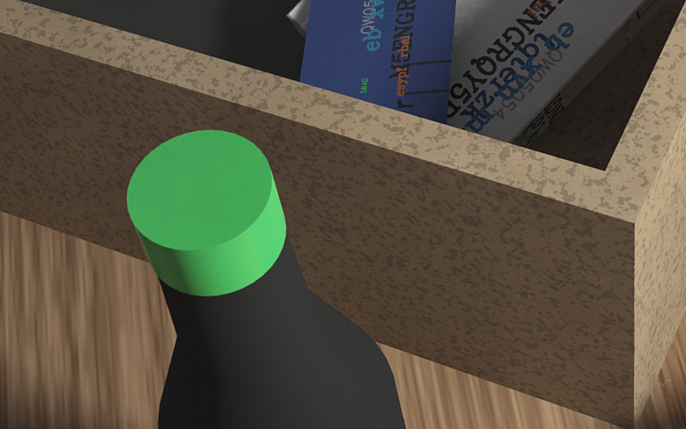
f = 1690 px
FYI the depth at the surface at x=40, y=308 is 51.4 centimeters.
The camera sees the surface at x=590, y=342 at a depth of 43.4 centimeters.
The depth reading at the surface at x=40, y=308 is 51.4 centimeters.
